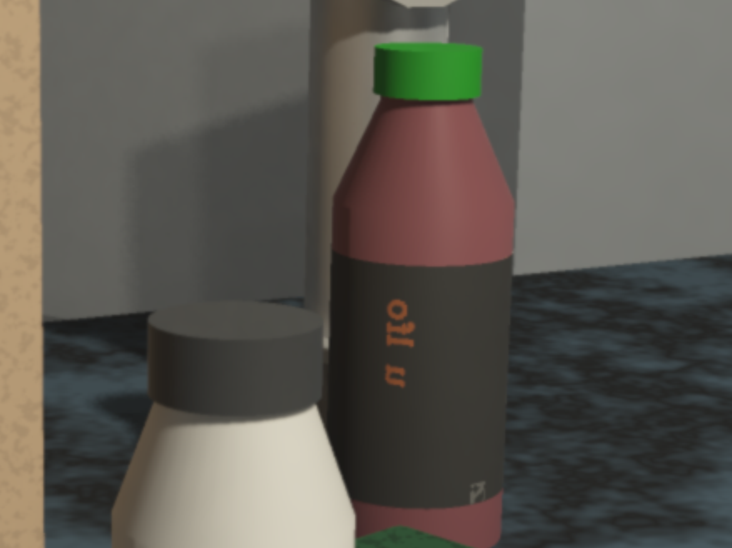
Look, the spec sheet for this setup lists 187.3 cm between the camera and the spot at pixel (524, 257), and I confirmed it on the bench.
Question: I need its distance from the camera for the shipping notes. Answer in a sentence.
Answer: The range from the camera to the spot at pixel (524, 257) is 187.3 cm.

